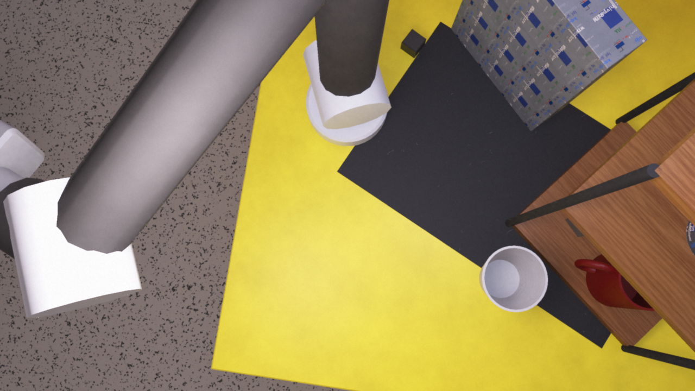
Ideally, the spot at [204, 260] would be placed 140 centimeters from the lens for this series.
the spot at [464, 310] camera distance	88.5 centimeters
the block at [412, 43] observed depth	91.3 centimeters
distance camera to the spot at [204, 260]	167.6 centimeters
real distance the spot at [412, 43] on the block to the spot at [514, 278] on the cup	37.9 centimeters
